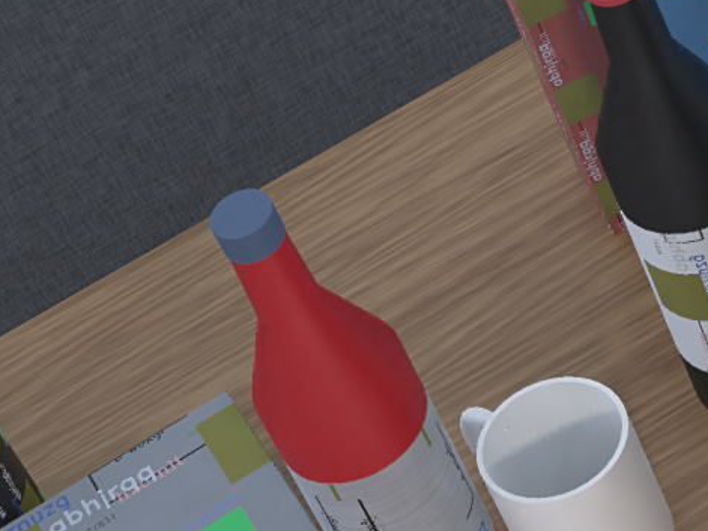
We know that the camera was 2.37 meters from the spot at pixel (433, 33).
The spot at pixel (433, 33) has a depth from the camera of 2.37 meters.
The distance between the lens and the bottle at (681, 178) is 1.56 meters.
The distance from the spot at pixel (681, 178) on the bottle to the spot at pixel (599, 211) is 0.27 meters.
